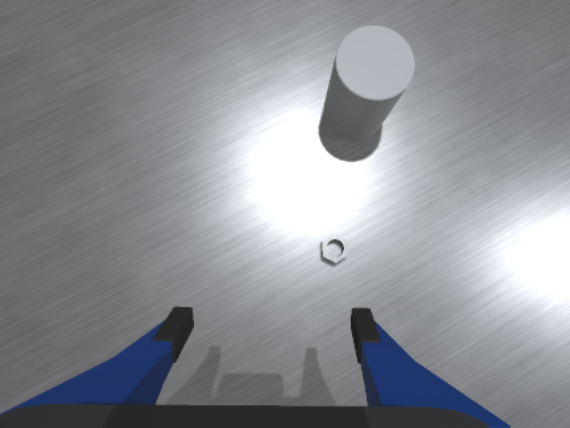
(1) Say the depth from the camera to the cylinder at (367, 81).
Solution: 17.8 centimetres
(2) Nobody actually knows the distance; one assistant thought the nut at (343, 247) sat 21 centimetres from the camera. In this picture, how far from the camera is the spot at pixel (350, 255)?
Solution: 22.3 centimetres
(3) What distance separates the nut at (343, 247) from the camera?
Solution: 21.7 centimetres
